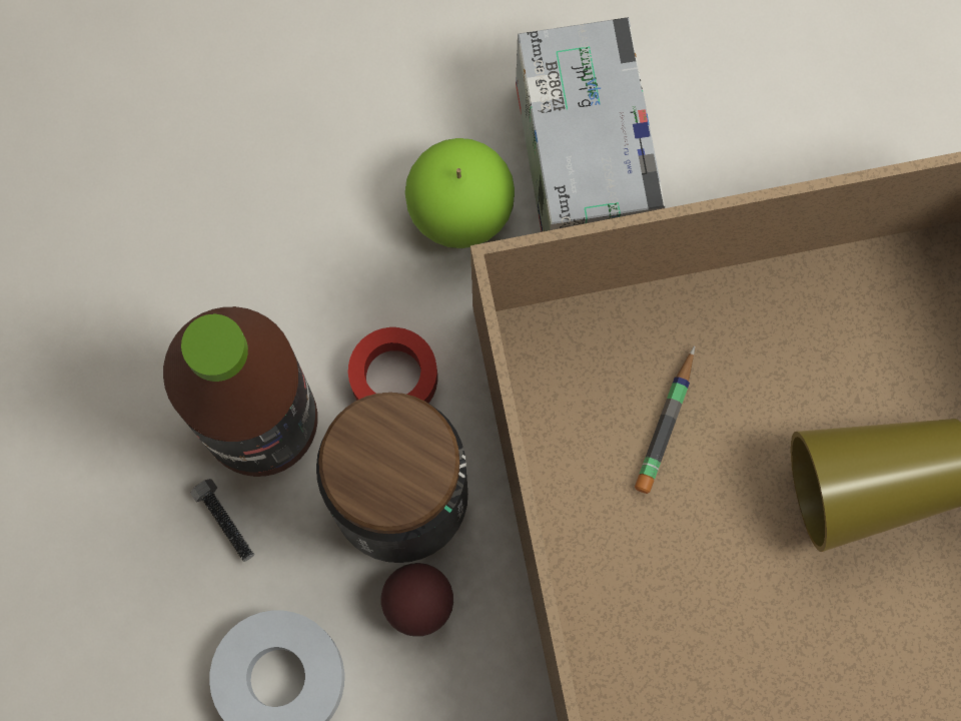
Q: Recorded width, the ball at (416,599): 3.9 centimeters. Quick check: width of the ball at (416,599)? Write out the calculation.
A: Real span ~ 3.9 cm (your figure)
So the width is 3.9 cm.
